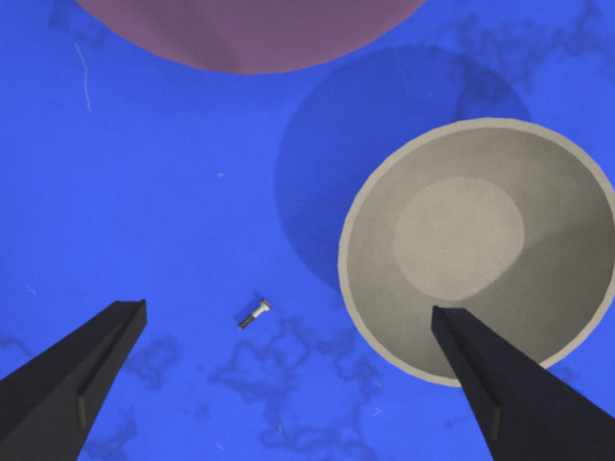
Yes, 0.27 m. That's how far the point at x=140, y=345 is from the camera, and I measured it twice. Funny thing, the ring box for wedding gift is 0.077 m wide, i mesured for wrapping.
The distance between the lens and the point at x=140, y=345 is 0.27 m.
